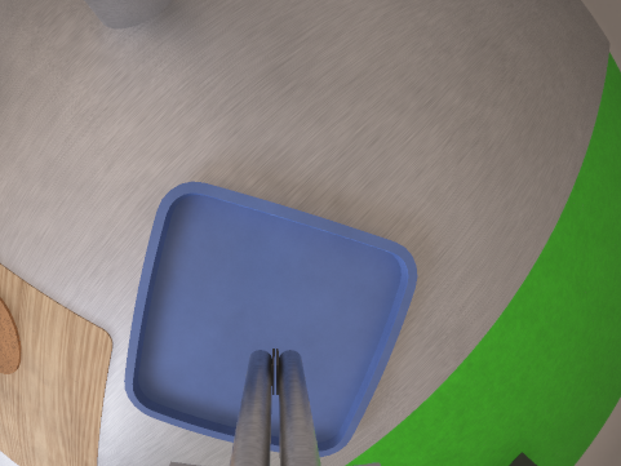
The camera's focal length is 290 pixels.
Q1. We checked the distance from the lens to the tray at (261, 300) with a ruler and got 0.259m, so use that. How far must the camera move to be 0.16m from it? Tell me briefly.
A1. That would be 0.099m.

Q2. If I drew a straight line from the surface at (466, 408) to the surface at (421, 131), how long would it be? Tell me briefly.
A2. 2.079m

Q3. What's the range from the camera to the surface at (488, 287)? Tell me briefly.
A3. Depth: 0.302m.

